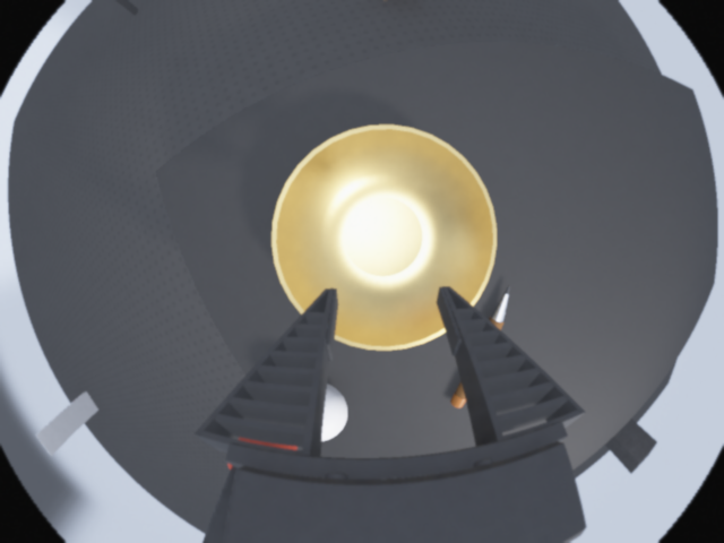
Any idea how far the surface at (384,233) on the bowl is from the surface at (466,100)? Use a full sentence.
A string stretched from the surface at (384,233) on the bowl to the surface at (466,100) would measure 147 mm.
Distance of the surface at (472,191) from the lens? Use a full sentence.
The depth of the surface at (472,191) is 157 mm.
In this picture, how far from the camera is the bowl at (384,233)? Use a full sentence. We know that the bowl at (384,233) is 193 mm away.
The z-distance from the camera to the bowl at (384,233) is 193 mm.
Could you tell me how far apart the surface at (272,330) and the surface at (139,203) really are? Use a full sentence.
Taking depth into account, the surface at (272,330) and the surface at (139,203) are 1384 mm apart.
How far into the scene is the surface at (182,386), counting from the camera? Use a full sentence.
Relative to the camera, the surface at (182,386) sits at a depth of 1158 mm.
